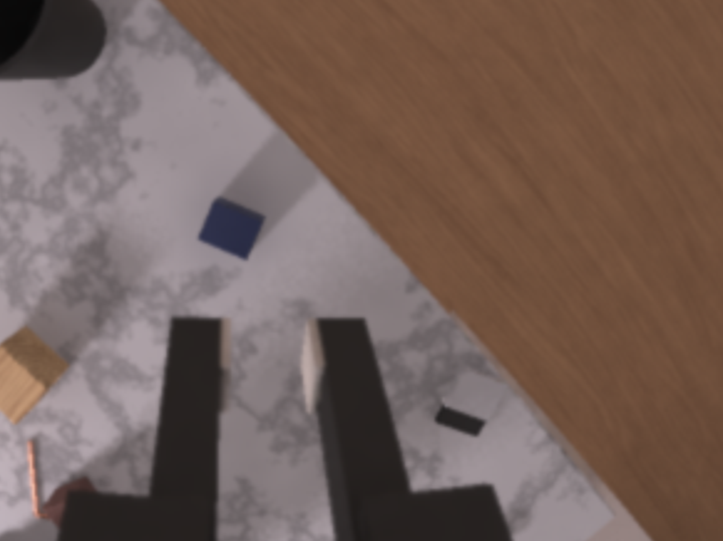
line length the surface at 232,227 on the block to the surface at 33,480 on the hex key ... 9 inches
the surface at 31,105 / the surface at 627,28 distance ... 52 inches
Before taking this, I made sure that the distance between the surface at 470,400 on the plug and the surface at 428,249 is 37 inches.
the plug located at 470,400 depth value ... 13 inches
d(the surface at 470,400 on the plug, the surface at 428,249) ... 37 inches
